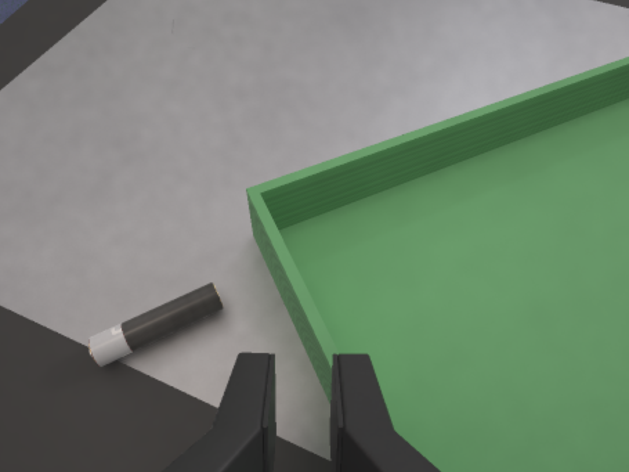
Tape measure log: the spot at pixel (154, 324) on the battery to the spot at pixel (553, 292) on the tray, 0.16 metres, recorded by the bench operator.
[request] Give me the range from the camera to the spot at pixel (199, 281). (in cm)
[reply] 19.5
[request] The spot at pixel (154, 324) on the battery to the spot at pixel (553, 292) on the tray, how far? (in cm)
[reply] 16
